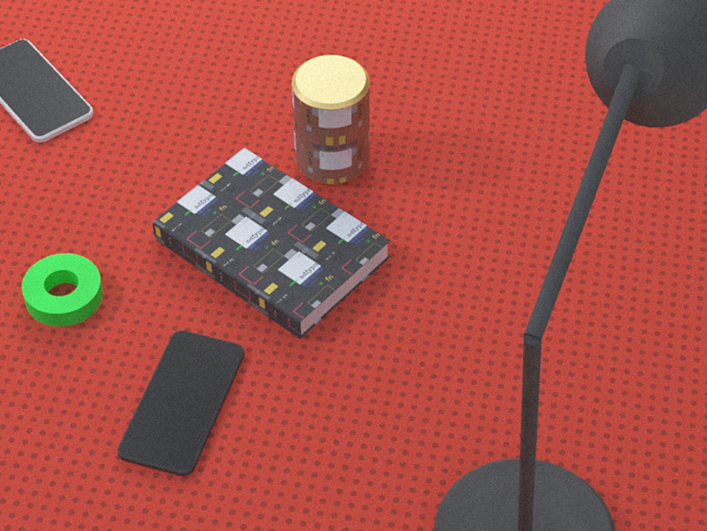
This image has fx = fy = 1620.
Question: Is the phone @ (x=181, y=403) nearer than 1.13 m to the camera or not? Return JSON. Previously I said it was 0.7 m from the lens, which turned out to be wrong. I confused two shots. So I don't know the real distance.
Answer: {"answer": false}

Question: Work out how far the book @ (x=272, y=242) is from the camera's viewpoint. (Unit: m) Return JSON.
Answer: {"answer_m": 1.51}

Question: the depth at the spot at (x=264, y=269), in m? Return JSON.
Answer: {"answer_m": 1.49}

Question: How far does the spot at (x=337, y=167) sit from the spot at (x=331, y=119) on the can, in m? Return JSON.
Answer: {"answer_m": 0.07}

